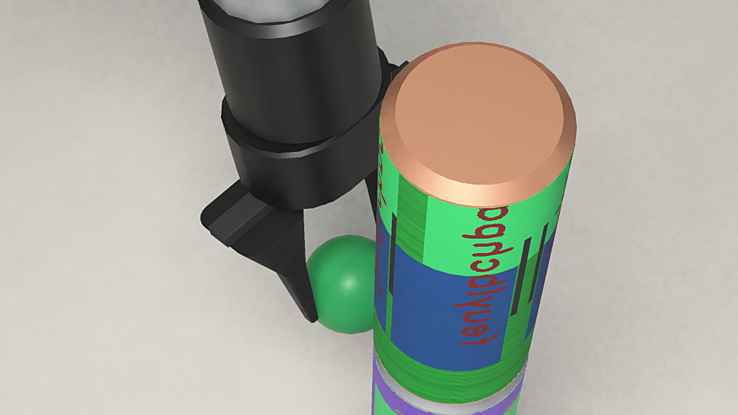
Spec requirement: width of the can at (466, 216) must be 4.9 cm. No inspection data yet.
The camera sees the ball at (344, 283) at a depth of 68.6 cm.
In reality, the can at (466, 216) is 5.2 cm wide.
